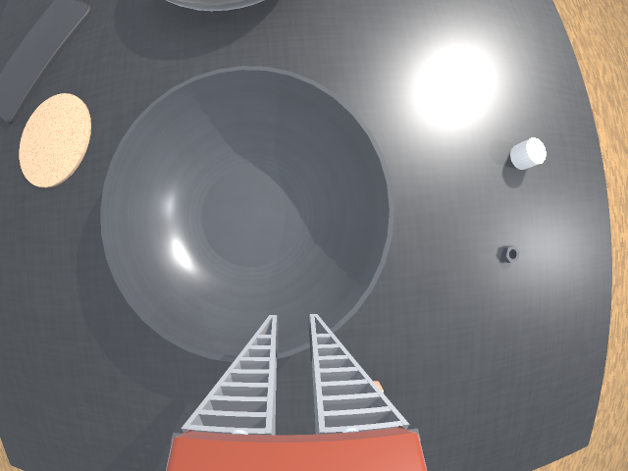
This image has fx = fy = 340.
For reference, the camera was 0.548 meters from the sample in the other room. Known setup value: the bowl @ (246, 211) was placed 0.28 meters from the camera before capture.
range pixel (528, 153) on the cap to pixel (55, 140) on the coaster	0.465 meters
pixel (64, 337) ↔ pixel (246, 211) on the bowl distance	0.234 meters
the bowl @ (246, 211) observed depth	0.28 meters
